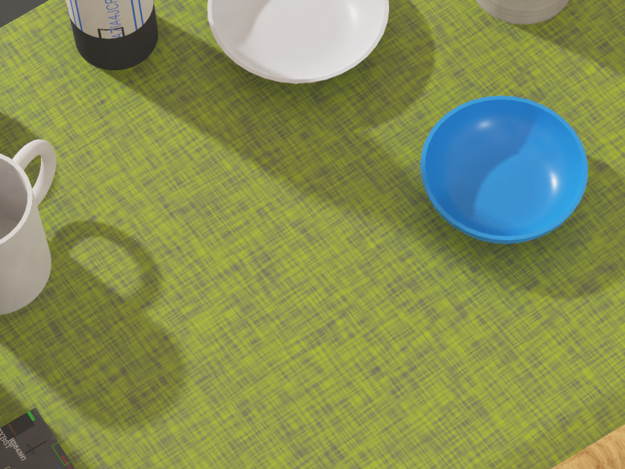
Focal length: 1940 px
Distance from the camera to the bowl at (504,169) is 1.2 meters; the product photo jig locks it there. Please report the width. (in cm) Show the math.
Distance ≈ 120.0 cm (as stated)
Edge pixels: (421, 170), (587, 170)
Apparent size = 587 − 421 = 166 px
Real size = distance × apparent size / focal length = 120.0 × 166 / 1940 = 10.3 cm
